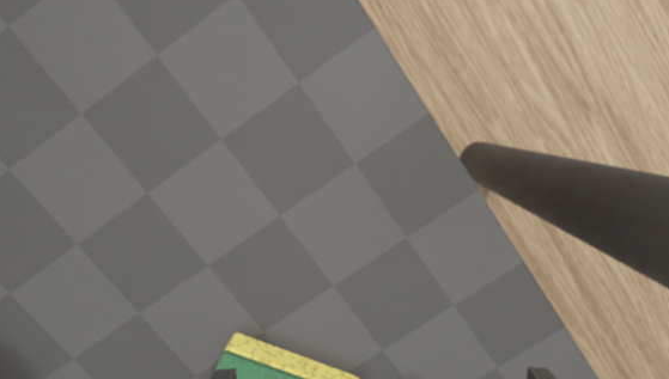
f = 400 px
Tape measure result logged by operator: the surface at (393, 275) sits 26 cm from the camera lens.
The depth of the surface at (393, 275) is 26 cm.
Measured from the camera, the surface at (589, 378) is 26.4 cm away.
